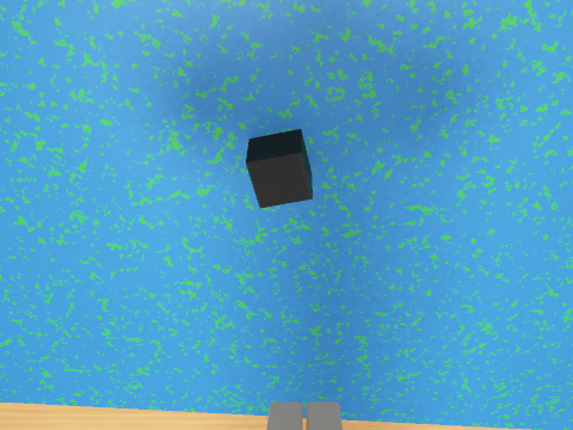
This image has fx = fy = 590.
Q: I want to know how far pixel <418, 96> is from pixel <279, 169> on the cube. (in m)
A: 0.062 m
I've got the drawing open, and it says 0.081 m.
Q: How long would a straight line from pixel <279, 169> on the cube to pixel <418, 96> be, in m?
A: 0.081 m
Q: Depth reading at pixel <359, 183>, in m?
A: 0.332 m
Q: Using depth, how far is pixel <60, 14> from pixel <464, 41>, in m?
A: 0.194 m
